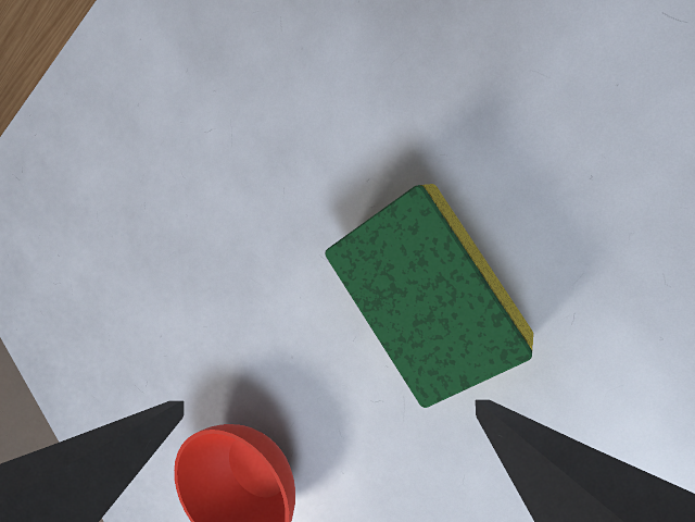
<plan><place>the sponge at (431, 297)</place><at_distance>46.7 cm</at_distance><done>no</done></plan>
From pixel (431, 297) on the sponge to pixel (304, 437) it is 16.5 cm.
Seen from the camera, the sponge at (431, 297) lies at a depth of 24.6 cm.
